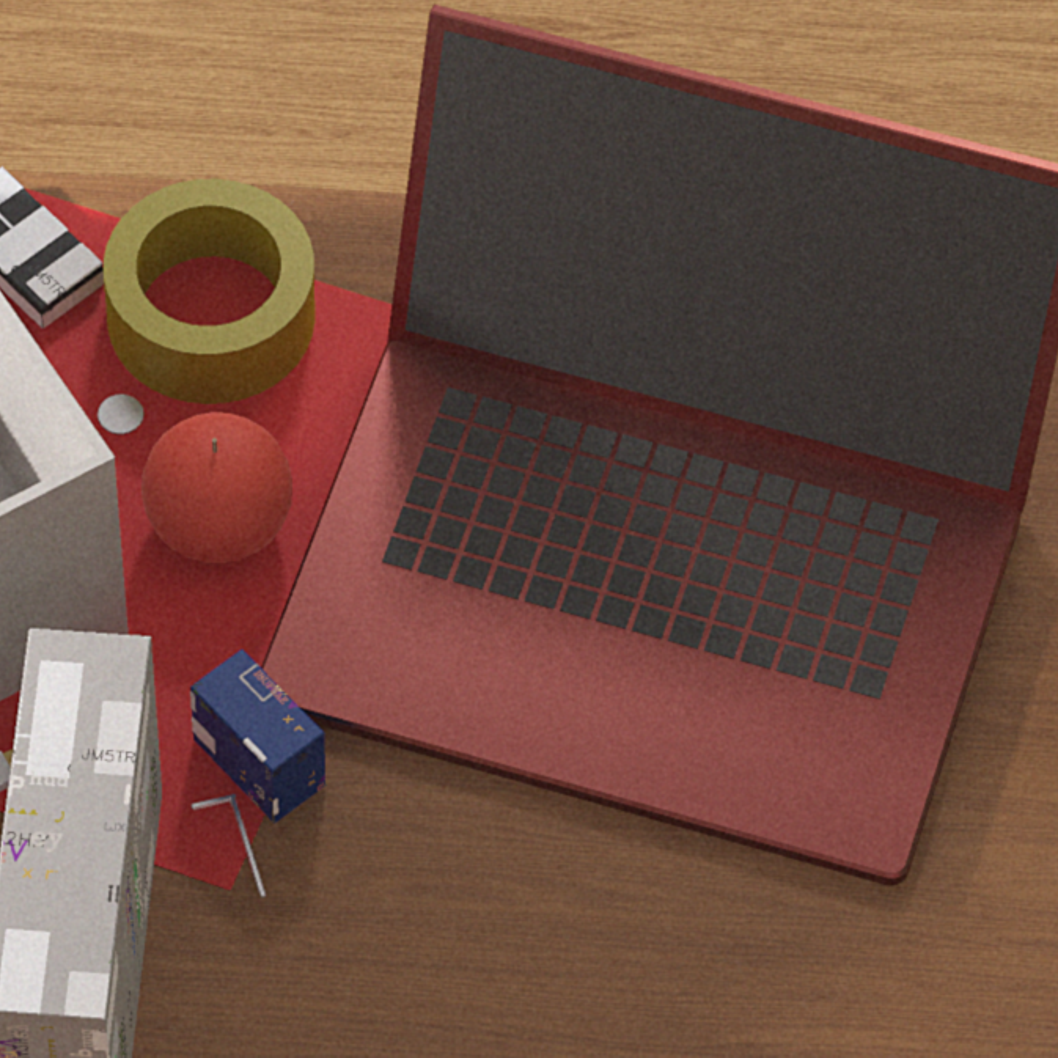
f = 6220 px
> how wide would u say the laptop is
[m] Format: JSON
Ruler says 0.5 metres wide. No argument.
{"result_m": 0.5}
